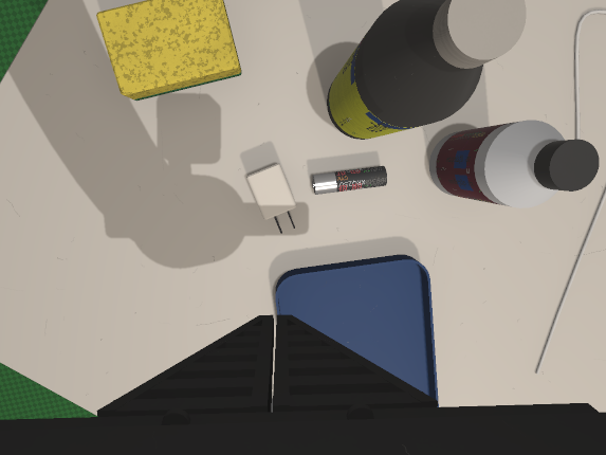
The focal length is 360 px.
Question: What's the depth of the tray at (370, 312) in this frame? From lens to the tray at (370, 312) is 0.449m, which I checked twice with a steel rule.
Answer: 0.449m.

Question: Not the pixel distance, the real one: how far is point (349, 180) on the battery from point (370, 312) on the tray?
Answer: 0.167m.

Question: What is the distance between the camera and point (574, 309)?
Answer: 0.473m.

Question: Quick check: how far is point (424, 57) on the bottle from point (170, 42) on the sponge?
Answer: 0.261m.

